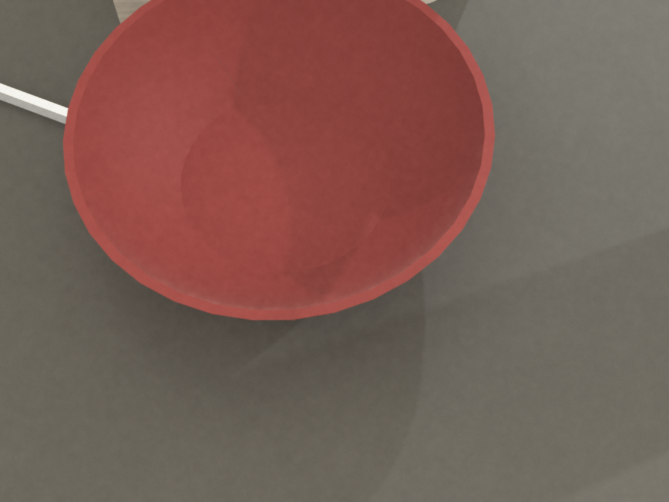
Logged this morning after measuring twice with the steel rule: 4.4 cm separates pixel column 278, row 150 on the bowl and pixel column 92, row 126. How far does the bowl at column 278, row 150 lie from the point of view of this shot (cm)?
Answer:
24.1 cm
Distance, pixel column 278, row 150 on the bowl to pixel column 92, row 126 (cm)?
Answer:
4.4 cm
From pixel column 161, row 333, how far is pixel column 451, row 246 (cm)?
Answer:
6.8 cm
